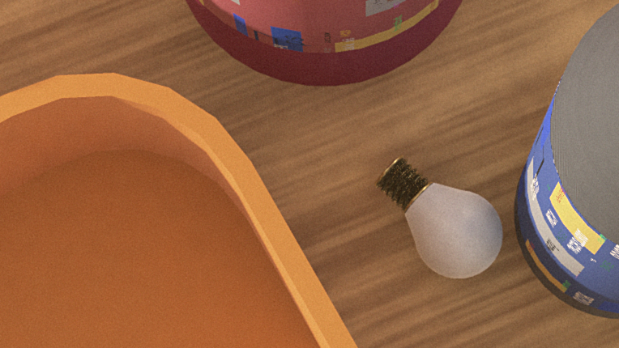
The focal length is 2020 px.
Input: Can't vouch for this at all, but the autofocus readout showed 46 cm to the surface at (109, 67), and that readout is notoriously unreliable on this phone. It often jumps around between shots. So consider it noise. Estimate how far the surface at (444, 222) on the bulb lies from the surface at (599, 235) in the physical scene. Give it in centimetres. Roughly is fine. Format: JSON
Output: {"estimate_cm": 9}
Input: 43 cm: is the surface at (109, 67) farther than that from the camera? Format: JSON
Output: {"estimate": true}
